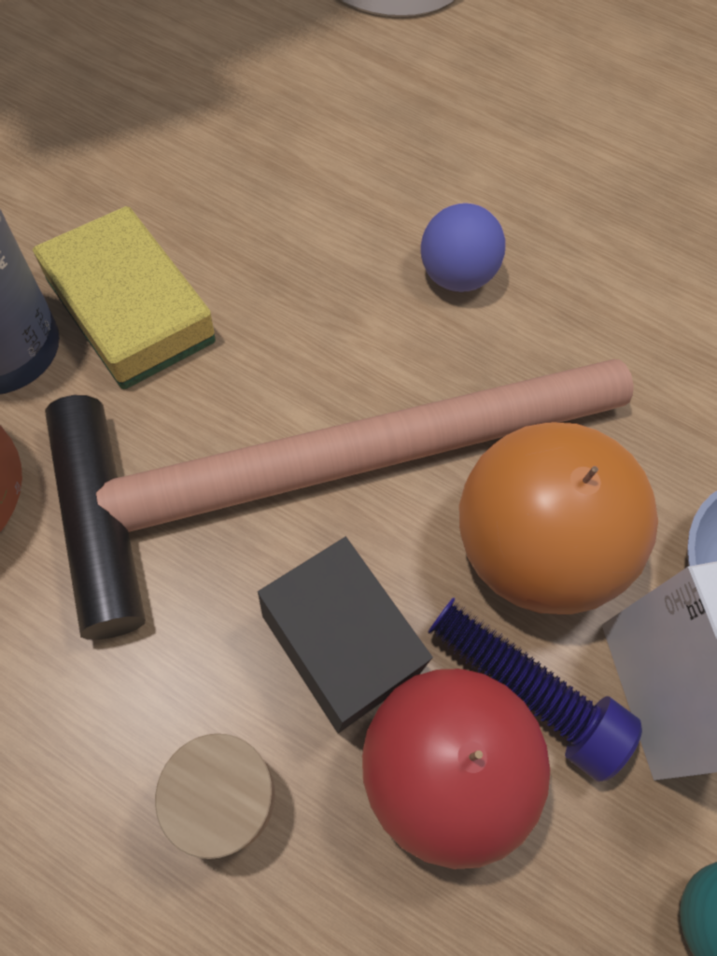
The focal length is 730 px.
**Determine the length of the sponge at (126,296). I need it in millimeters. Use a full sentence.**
The span of the sponge at (126,296) along its longest direction is 88 mm.

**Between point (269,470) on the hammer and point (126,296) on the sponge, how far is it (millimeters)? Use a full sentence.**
Taking depth into account, point (126,296) on the sponge and point (269,470) on the hammer are 120 mm apart.

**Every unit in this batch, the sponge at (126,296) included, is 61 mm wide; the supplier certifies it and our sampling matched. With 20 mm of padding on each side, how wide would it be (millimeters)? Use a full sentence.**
That would be 101 mm.

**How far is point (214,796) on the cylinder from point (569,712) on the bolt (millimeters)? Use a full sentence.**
The Euclidean distance from point (214,796) on the cylinder to point (569,712) on the bolt measures 151 mm.

